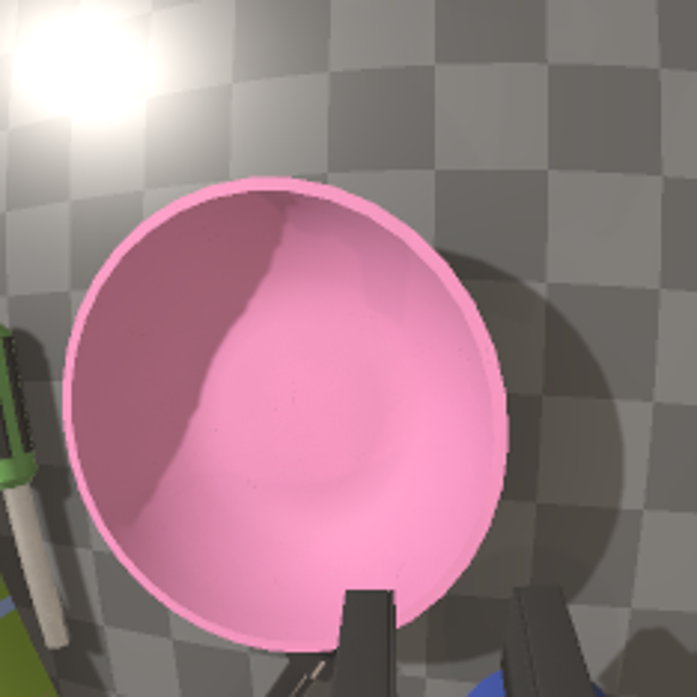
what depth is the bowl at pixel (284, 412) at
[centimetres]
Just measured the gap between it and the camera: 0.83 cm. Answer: It looks closer to 18.5 cm, so I'd double-check that 0.83 cm.
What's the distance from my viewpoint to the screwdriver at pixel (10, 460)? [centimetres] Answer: It's roughly 20.2 cm from the lens.
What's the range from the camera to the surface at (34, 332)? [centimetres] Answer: Roughly 21.3 cm from the viewpoint.
